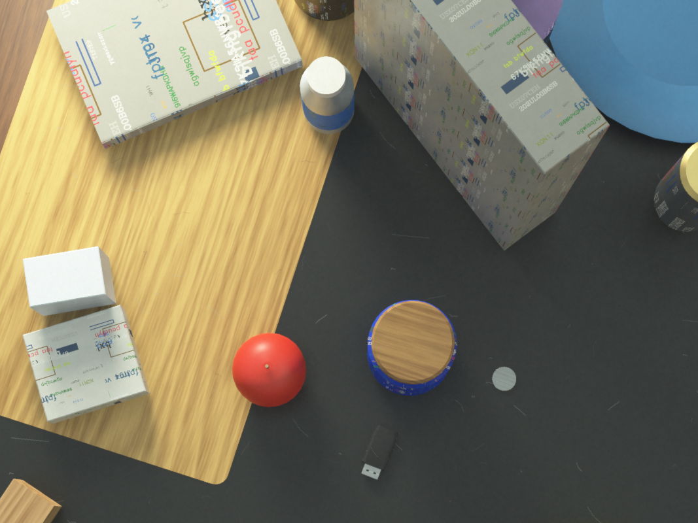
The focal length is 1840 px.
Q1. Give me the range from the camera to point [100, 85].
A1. around 1.53 meters

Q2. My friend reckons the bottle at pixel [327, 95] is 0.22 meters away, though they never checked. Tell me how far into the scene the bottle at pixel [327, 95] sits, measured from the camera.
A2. around 1.43 meters

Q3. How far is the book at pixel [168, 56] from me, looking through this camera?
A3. around 1.53 meters

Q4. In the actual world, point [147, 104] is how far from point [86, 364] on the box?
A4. around 0.22 meters

